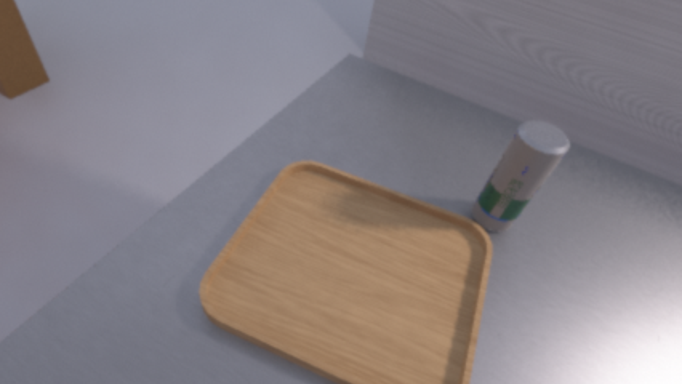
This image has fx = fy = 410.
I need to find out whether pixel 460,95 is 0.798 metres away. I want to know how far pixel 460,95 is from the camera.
0.825 metres.

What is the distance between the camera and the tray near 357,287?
0.428 metres.

